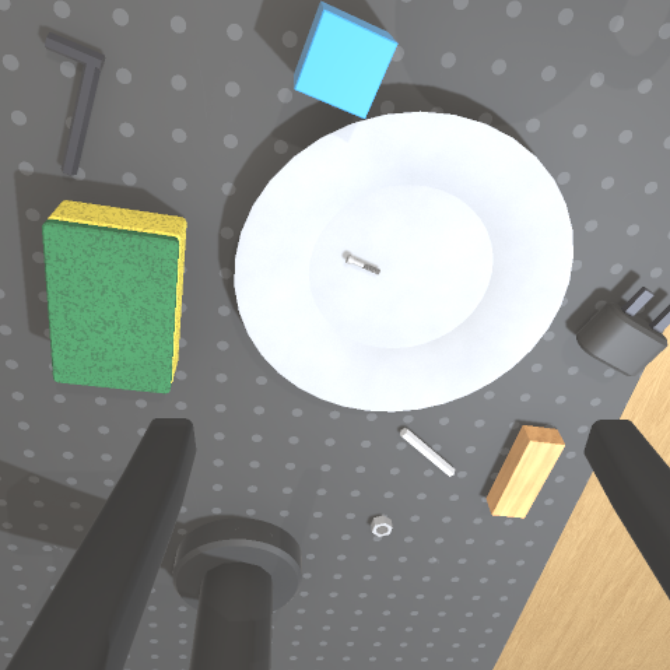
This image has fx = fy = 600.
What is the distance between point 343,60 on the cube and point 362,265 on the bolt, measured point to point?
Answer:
~10.4 cm
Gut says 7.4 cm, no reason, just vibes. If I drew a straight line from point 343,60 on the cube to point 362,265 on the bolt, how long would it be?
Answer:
~10.4 cm
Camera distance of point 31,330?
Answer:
~32.3 cm
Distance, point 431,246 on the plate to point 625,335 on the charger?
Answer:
~11.7 cm
